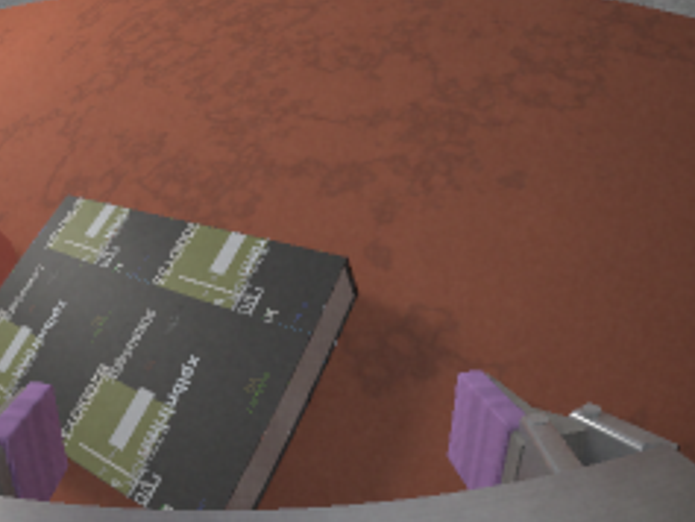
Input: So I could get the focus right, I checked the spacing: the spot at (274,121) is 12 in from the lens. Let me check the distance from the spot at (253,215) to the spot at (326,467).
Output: 5.3 in
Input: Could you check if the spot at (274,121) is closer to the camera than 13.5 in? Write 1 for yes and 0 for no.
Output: 1
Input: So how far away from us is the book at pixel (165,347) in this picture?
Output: 7.6 in
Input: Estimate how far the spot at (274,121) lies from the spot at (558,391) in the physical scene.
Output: 8.6 in
